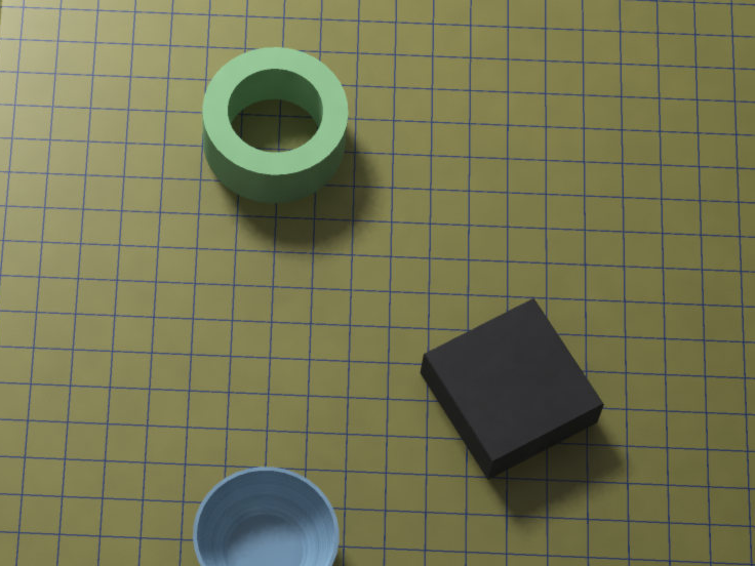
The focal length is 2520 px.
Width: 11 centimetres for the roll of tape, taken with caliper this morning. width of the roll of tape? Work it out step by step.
Physical span ≈ 11.0 cm, as given
So the width is 11.0 cm.
